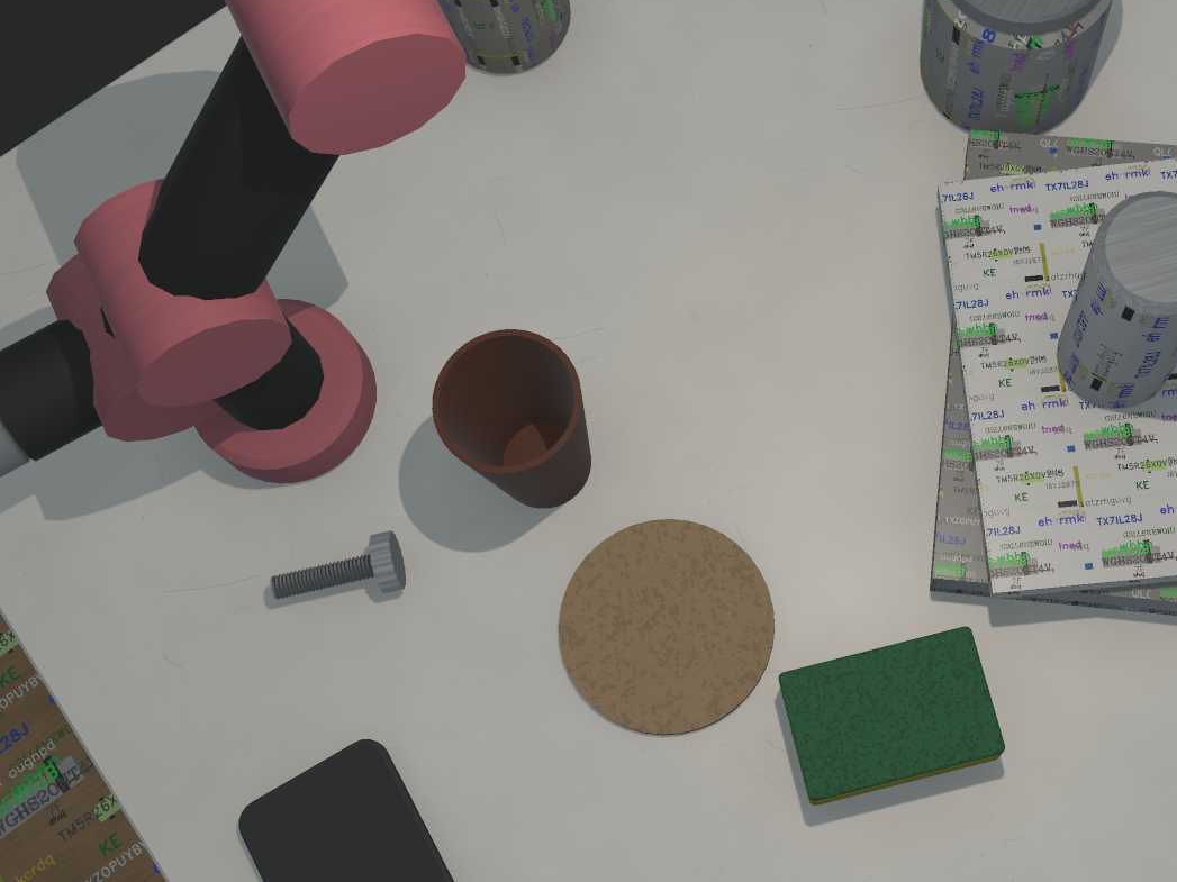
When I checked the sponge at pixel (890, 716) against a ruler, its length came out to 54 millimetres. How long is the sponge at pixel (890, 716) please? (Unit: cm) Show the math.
True size = 5.4 cm, as given
Answer: 5.4 cm
